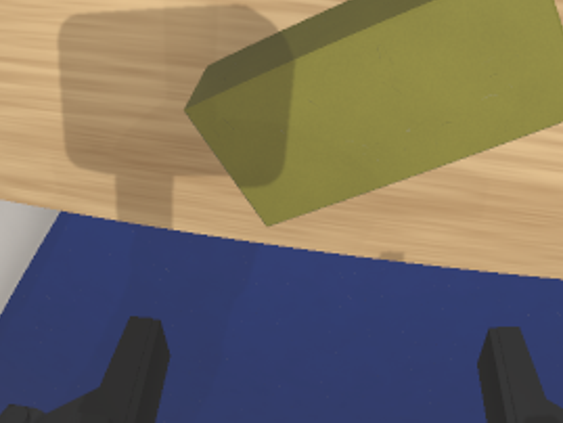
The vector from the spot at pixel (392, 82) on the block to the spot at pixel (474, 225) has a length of 7.9 cm.
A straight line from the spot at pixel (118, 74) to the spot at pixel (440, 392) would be 133.1 cm long.
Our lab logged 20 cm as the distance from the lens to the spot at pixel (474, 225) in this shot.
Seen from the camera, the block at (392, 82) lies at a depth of 14 cm.
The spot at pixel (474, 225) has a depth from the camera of 20 cm.
